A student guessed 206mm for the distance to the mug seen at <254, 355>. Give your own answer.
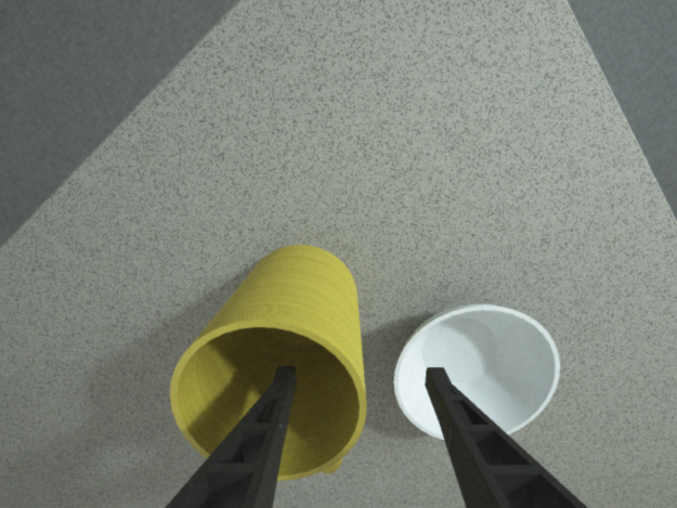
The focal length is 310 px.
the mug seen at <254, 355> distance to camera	214mm
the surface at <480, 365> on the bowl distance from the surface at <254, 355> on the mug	176mm
